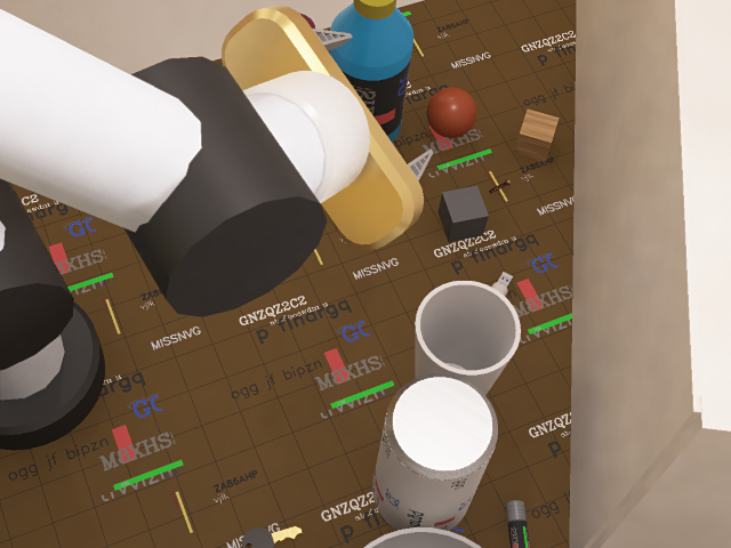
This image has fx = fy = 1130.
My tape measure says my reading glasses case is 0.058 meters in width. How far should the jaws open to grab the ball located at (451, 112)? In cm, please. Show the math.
Depth ≈ 88.1 cm
Endpoints: (427, 113), (476, 113)
Span in pixels = 476 − 427 = 49 px
Real span = depth × span in pixels / focal length = 88.1 × 49 / 1130 = 3.8 cm
